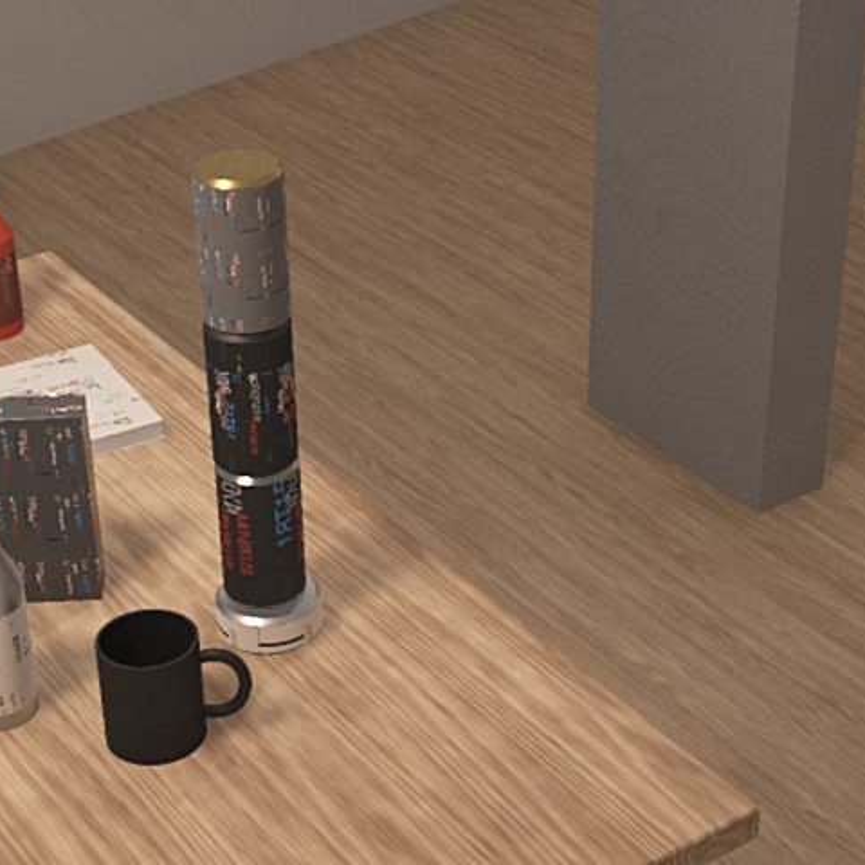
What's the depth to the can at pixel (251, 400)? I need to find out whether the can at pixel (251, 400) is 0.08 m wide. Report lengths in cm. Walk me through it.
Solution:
Actual size ≈ 6.3 cm
Endpoints: (210, 400), (294, 396)
Apparent size = √((294 − 210)² + (400 − 396)²) = 84 px
Focal length ≈ 2060 px
Distance = focal length × actual size / apparent size = 2060 × 6.3 / 84 = 154.5 cm
